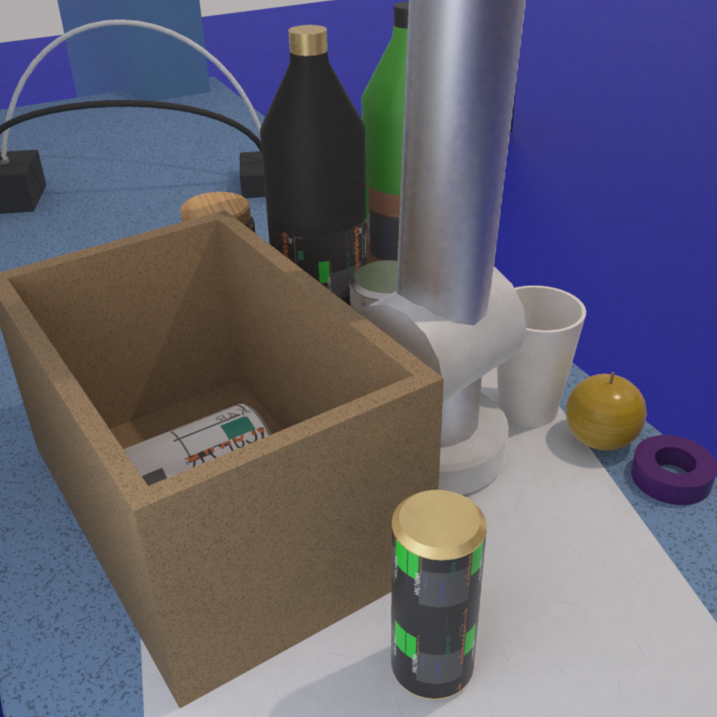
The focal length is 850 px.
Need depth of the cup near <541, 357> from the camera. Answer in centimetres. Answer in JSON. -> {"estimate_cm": 69.6}
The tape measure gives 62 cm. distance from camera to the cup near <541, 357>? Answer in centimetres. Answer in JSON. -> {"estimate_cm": 62}
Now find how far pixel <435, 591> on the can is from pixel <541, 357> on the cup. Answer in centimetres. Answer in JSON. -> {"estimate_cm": 25.1}
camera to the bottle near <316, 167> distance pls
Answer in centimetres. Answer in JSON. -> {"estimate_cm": 61.2}
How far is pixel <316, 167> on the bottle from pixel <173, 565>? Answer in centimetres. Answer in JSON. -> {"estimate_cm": 31.3}
